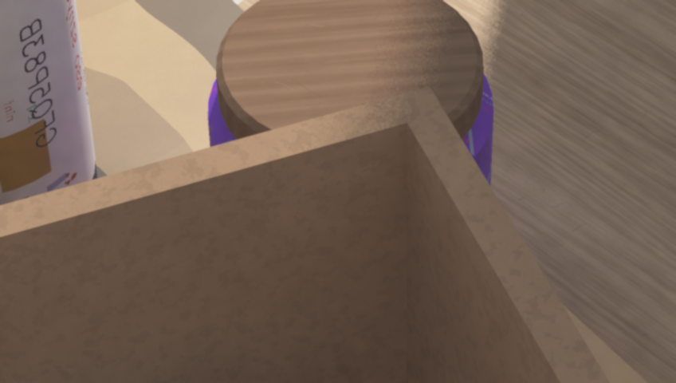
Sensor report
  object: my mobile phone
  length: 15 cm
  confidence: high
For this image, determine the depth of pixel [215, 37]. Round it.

Looks like 91 cm.

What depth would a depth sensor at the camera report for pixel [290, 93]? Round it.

Somewhere near 71 cm.

